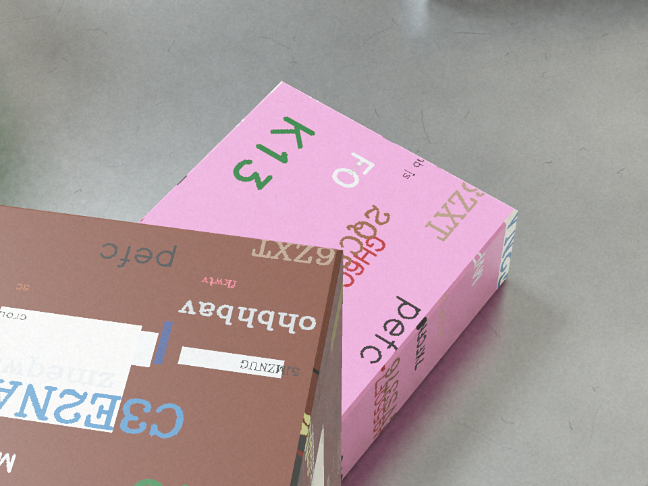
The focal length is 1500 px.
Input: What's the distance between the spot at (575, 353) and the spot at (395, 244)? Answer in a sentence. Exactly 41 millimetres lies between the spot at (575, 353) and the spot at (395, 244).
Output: It comes to 41 millimetres.
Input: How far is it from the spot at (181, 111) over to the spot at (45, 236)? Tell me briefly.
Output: 166 millimetres
